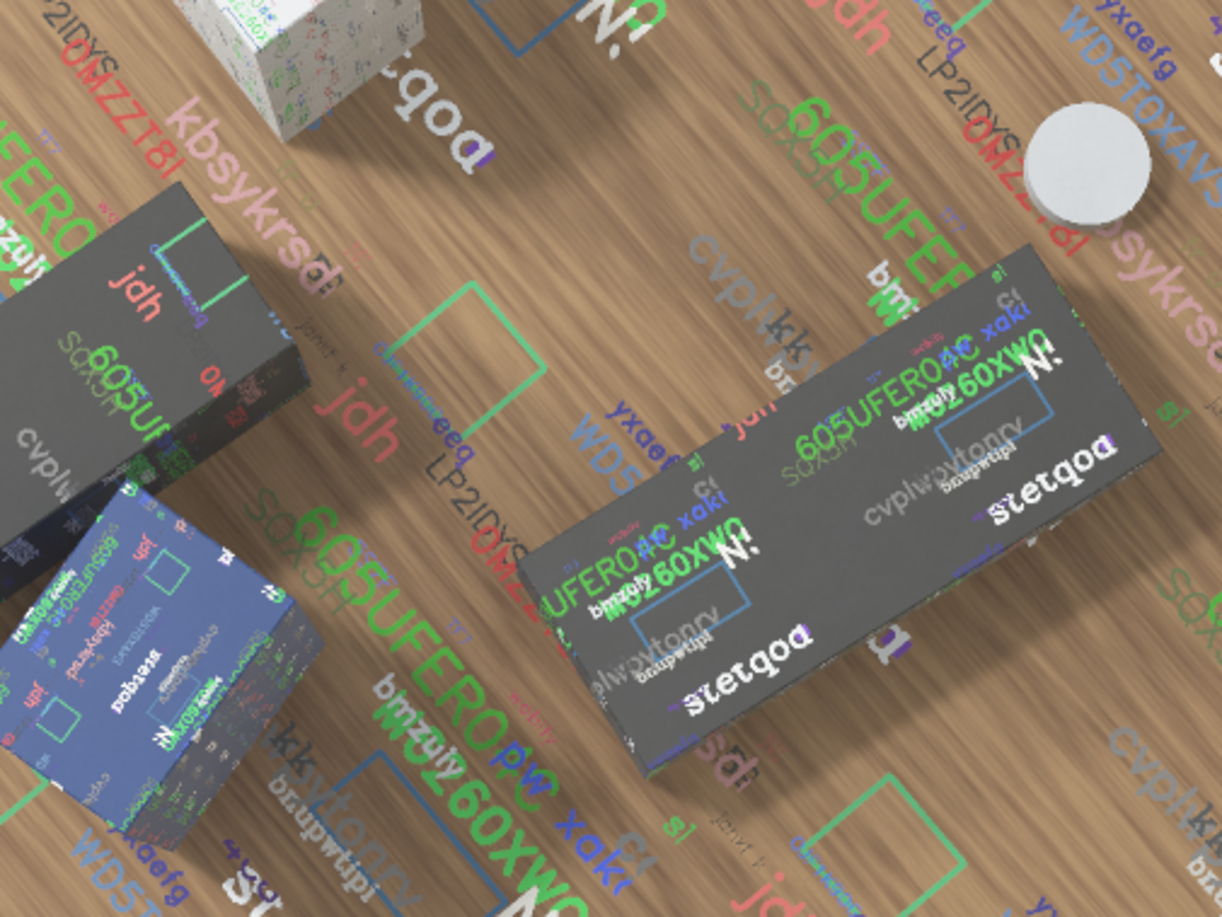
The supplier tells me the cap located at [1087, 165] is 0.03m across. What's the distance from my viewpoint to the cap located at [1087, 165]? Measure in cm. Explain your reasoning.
Physical span = 3.0 cm (your figure)
Edge pixels: (1024, 166), (1148, 166)
Apparent span = 1148 - 1024 = 124 px
Focal length ≈ 4380 px
Distance from the camera = focal length · physical span / apparent span = 4380 · 3.0 / 124 = 106.0 cm
